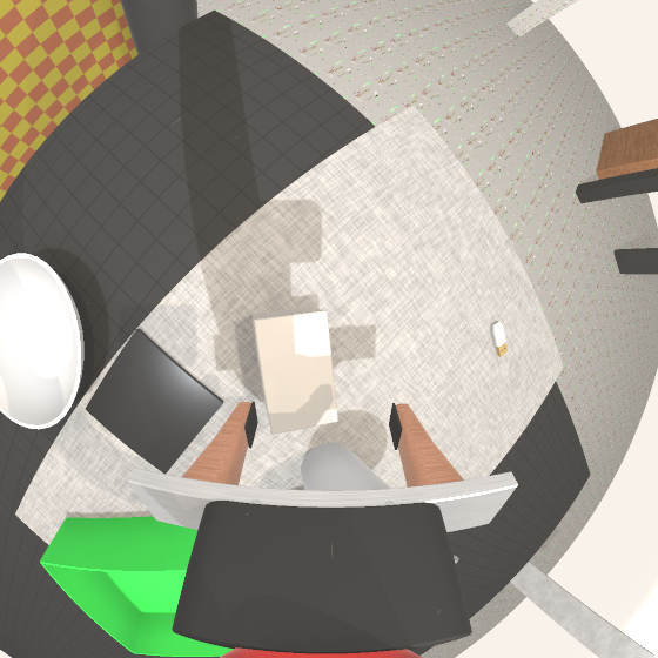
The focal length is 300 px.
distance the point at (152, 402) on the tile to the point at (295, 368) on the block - 114 mm
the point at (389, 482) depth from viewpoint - 252 mm
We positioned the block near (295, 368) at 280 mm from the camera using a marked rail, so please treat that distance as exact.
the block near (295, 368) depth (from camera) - 280 mm
